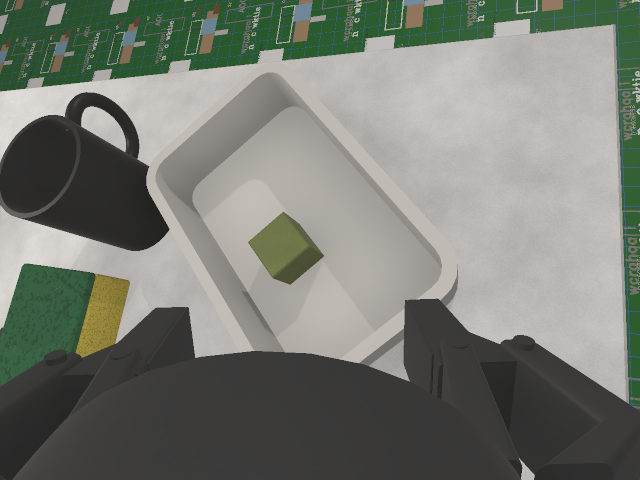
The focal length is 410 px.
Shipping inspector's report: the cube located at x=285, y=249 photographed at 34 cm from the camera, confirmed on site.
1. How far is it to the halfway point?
17 cm
